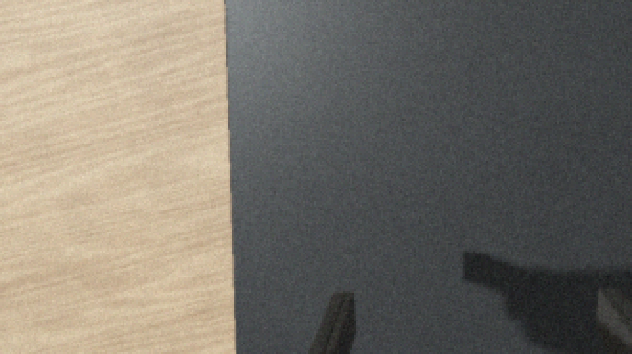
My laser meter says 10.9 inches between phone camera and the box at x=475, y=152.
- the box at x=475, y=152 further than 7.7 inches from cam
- Yep.
